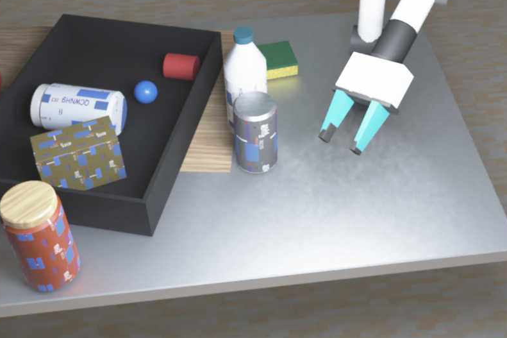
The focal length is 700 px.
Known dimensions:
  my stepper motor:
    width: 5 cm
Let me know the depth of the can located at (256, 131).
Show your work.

Physical span ≈ 6.3 cm
Endpoints: (234, 132), (276, 131)
Span in pixels = sqrt((276 - 234)^2 + (132 - 131)^2) = 42 px
Distance = focal length * physical span / span in pixels = 700 * 6.3 / 42 = 105.0 cm
